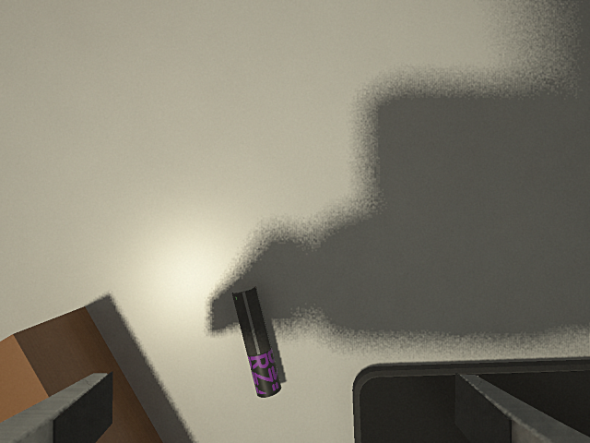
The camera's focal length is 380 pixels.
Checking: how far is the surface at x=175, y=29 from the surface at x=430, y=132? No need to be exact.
roughly 5 in
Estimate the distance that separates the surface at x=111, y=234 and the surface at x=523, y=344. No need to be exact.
roughly 7 in
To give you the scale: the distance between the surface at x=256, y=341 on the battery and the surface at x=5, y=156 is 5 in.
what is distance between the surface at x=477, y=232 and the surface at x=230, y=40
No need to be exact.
roughly 5 in
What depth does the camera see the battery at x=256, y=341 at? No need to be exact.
roughly 6 in
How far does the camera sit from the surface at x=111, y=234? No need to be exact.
roughly 6 in
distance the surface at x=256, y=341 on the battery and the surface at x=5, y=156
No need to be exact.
5 in
